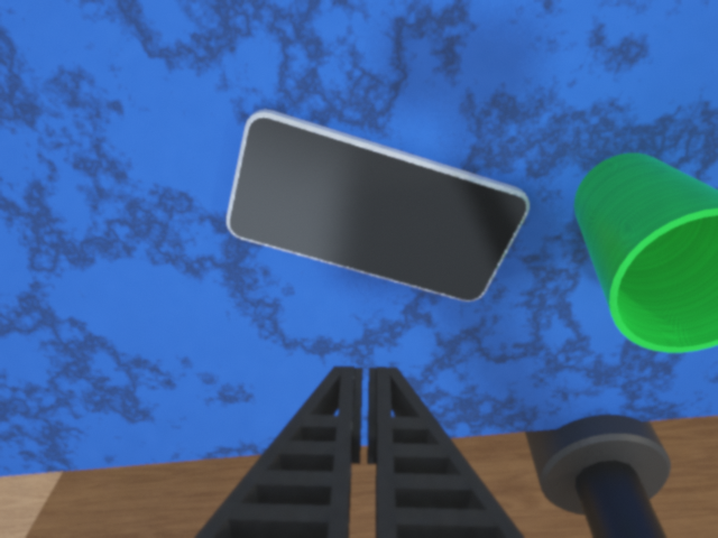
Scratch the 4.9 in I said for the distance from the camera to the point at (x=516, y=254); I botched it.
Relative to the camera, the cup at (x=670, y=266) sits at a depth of 10.8 in.
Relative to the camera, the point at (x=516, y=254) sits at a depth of 12.5 in.
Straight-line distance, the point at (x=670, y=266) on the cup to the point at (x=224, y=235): 9.3 in.
